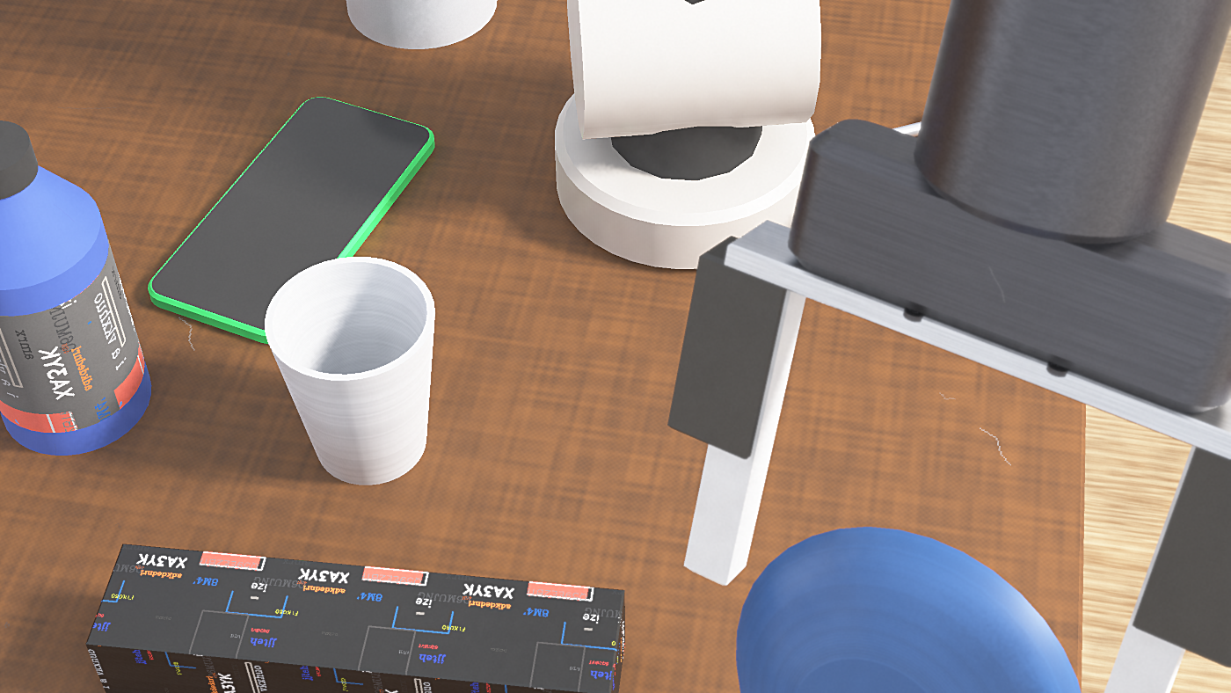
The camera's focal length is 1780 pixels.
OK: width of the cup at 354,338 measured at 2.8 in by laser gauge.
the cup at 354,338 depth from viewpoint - 34.4 in
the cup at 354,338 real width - 2.8 in
